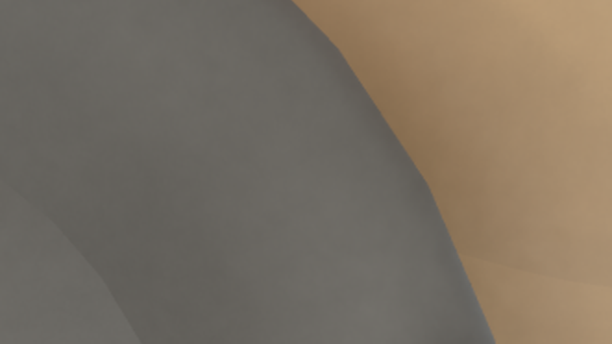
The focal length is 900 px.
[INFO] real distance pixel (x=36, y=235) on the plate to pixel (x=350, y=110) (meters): 0.056
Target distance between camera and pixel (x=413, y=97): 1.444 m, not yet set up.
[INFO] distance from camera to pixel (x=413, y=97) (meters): 0.131
